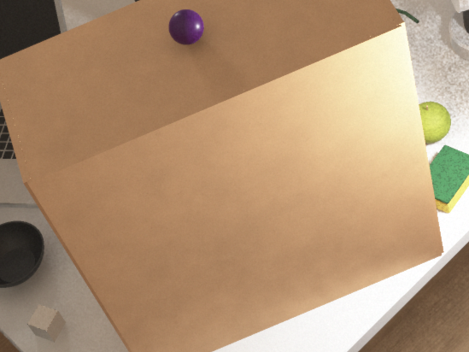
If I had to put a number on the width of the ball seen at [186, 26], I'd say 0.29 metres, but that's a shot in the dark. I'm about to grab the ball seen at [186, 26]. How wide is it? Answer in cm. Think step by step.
Distance ≈ 143.0 cm
Opposite edges: (168, 27), (203, 27)
Apparent size = 203 − 168 = 35 px
Focal length ≈ 1200 px
Physical size = distance × apparent size / focal length = 143.0 × 35 / 1200 = 4.2 cm
